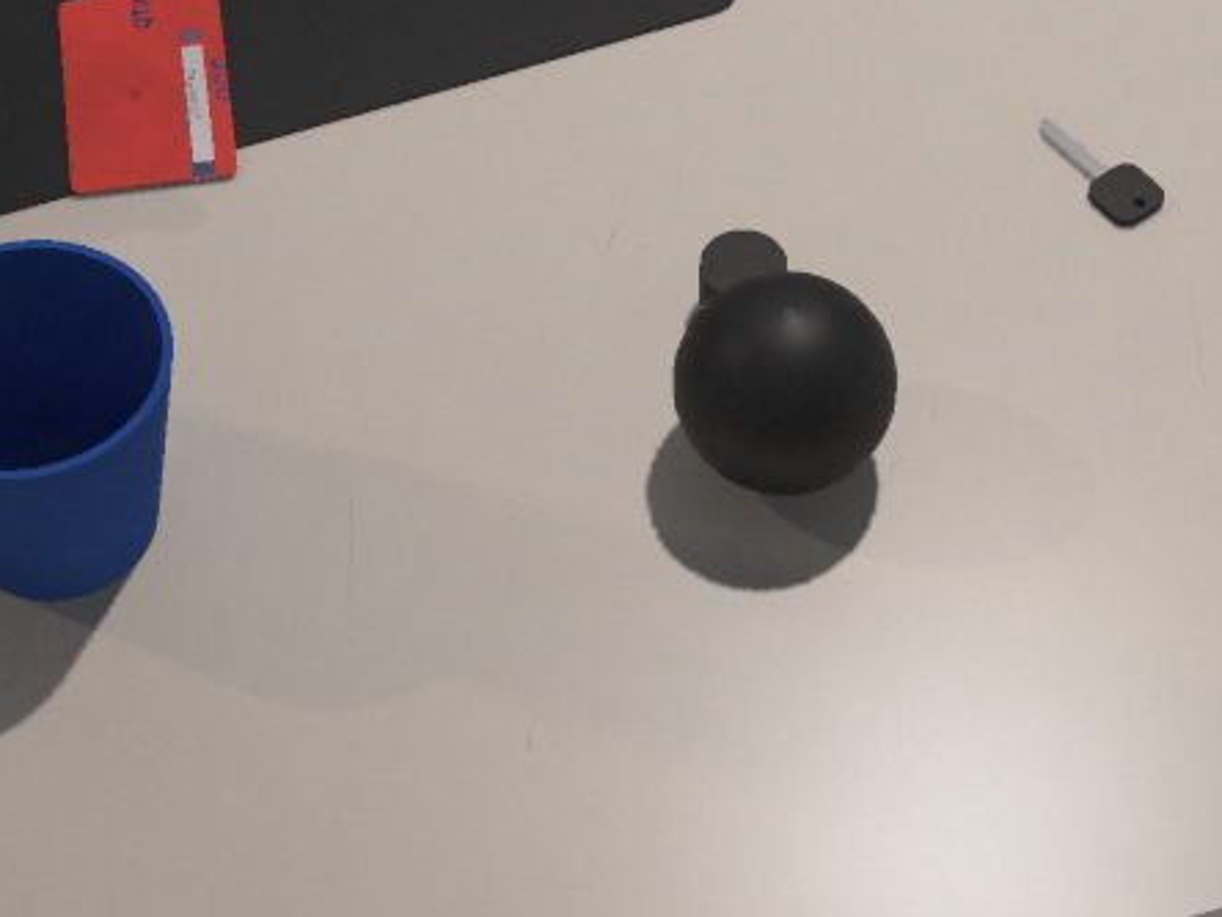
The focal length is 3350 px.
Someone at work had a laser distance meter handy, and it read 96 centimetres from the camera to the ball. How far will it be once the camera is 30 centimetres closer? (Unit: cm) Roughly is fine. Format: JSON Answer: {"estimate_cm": 66}
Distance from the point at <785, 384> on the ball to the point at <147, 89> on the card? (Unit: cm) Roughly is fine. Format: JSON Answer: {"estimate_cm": 27}
